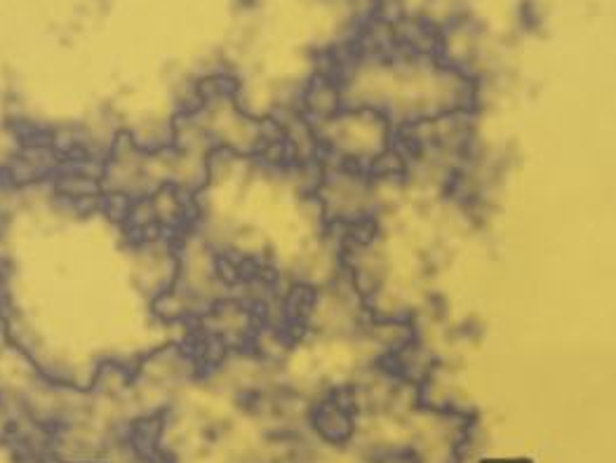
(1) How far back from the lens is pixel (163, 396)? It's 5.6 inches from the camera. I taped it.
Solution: 5.6 inches
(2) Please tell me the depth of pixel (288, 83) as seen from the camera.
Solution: 5.2 inches
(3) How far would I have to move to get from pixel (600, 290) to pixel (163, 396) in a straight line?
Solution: 2.5 inches
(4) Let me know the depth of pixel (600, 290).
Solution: 5.1 inches
